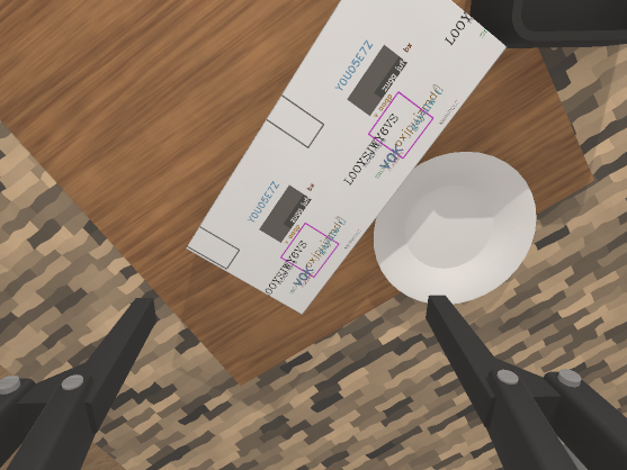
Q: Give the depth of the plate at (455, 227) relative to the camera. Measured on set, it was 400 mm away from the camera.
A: 400 mm
